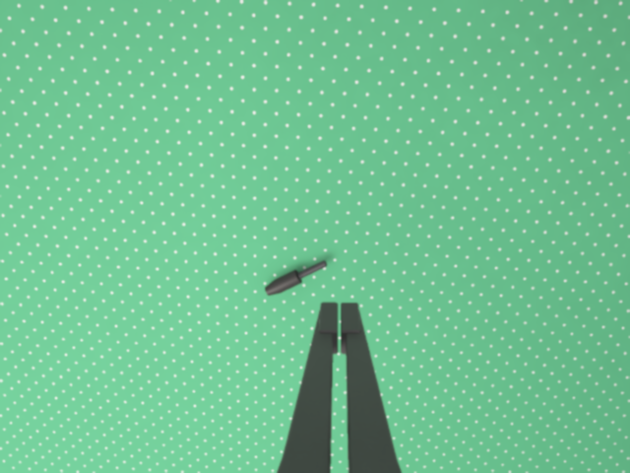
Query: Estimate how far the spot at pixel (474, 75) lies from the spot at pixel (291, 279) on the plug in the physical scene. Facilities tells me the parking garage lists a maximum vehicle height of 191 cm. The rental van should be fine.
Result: ~14 cm
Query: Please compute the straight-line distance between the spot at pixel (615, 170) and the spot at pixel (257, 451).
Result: ~28 cm
